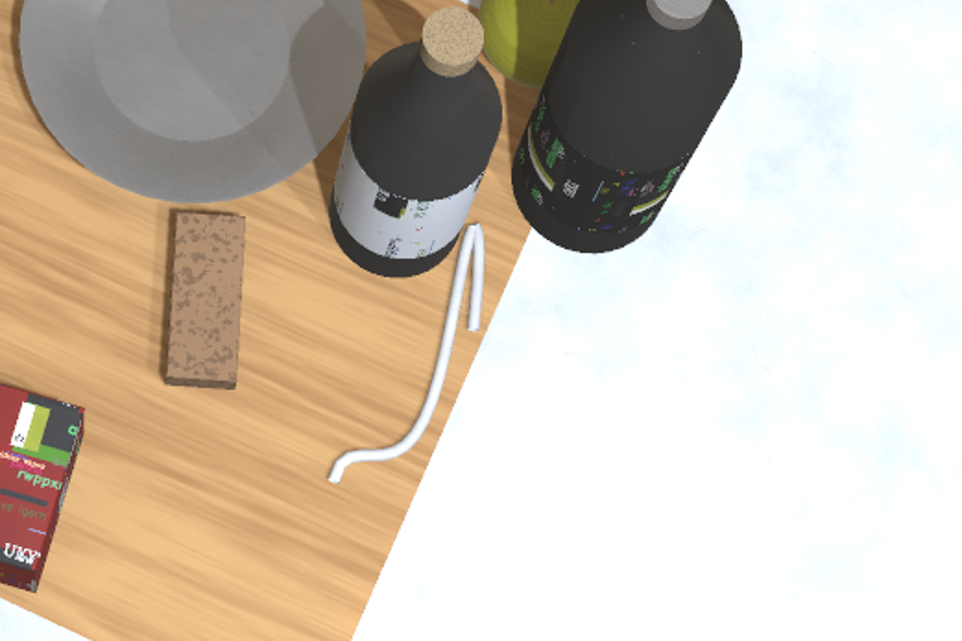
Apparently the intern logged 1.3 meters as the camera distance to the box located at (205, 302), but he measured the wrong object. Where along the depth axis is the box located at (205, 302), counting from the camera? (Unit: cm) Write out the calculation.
True span ≈ 3.9 cm
Edge pixels: (170, 298), (240, 302)
Span in the image = √((240 − 170)² + (302 − 298)²) = 70 px
Focal length ≈ 3370 px
Distance from the camera = focal length × true span / span in the image = 3370 × 3.9 / 70 = 187.8 cm
